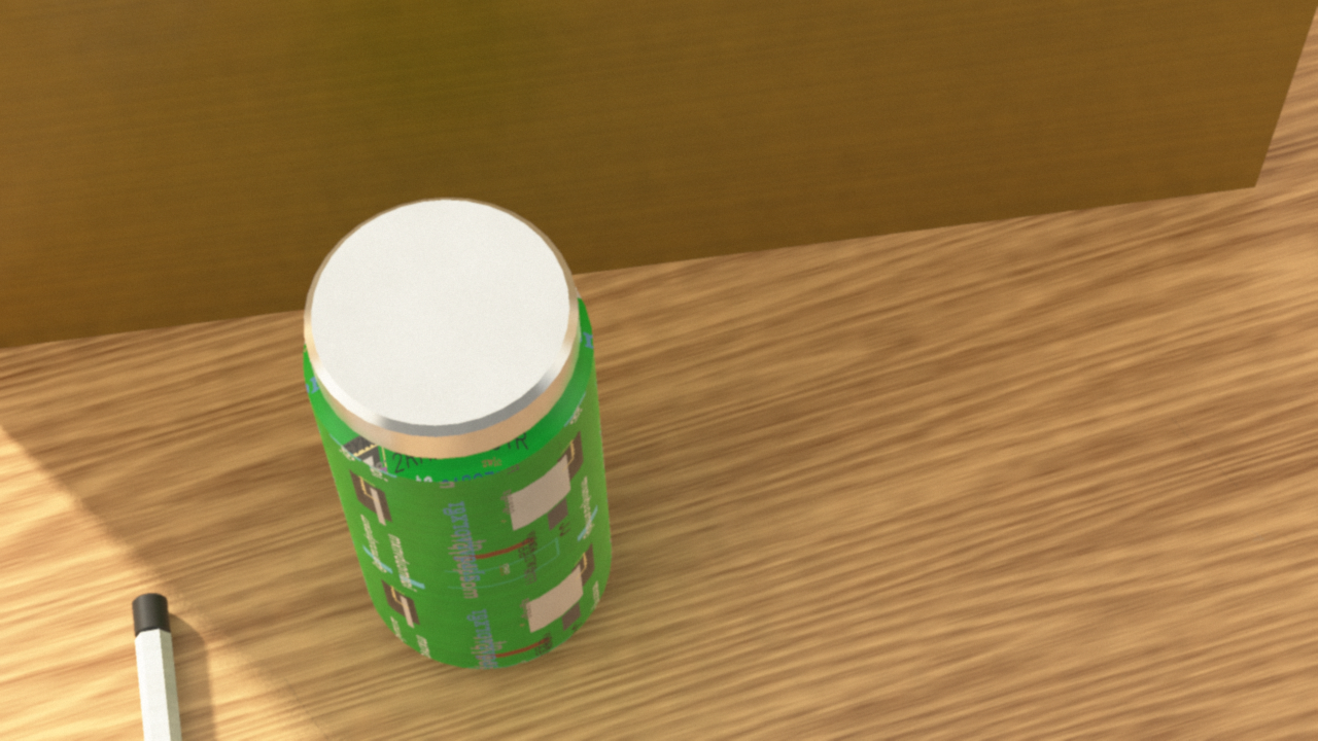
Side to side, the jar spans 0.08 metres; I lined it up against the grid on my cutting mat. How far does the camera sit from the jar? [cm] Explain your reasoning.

Real size = 8.0 cm (from the question)
Edges: (323, 446), (599, 421)
Apparent size = √((599 − 323)² + (446 − 421)²) = 277 px
Focal length ≈ 2580 px
Depth = focal length × real size / apparent size = 2580 × 8.0 / 277 = 74.5 cm
